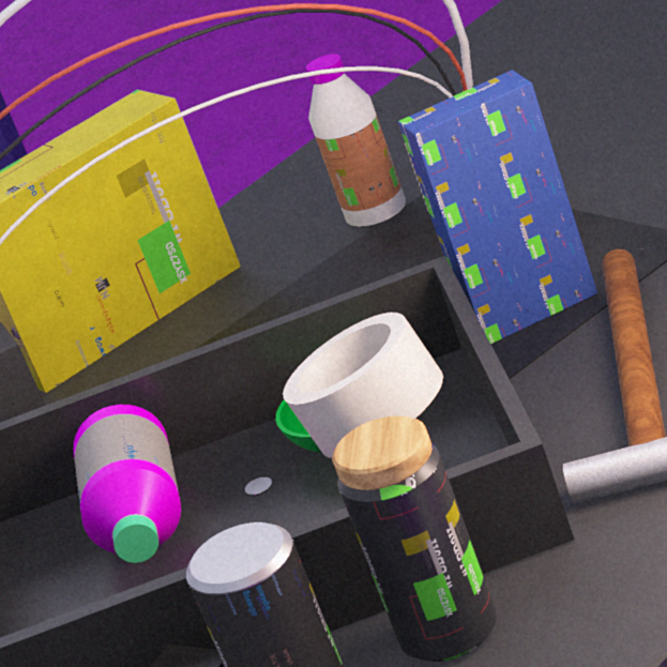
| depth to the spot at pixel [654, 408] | 5 feet |
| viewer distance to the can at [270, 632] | 4.4 feet |
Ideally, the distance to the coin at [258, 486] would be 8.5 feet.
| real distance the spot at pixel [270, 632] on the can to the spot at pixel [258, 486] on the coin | 1 foot |
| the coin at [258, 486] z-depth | 5.4 feet |
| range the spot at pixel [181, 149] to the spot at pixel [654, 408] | 1.8 feet |
